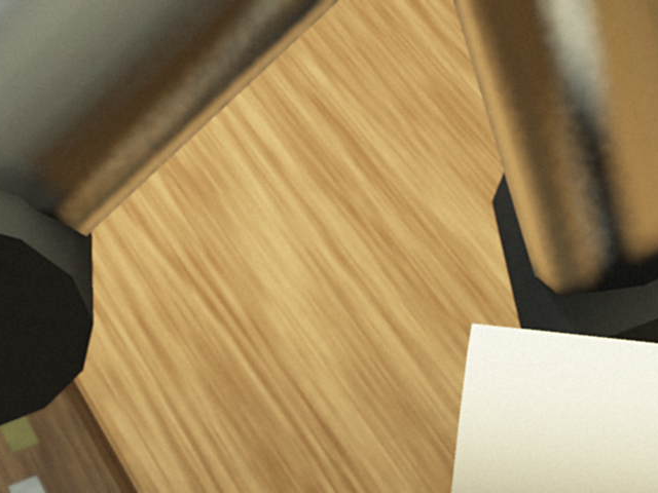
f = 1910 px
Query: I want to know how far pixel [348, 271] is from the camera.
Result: 0.88 m
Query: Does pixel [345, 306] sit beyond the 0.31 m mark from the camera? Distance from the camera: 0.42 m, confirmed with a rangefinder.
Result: yes
